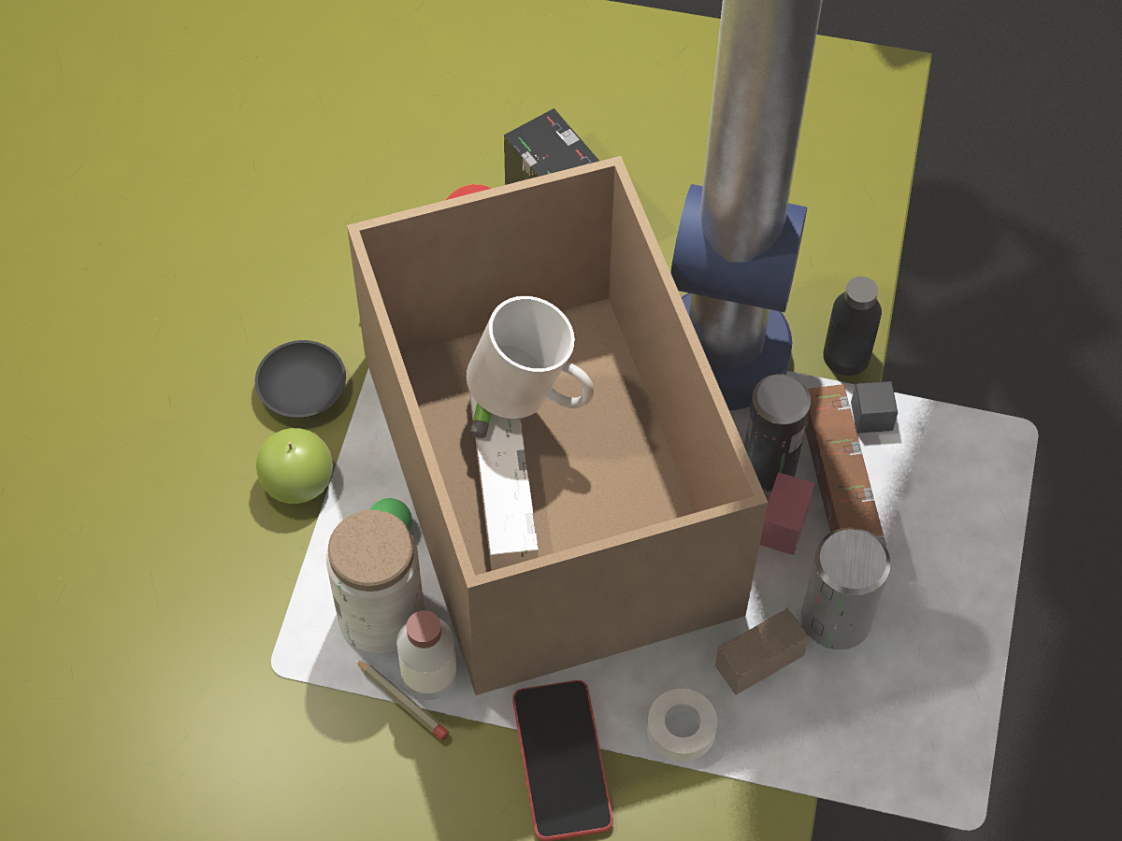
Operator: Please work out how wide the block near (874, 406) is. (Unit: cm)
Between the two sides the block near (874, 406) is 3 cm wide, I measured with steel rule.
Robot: 3 cm
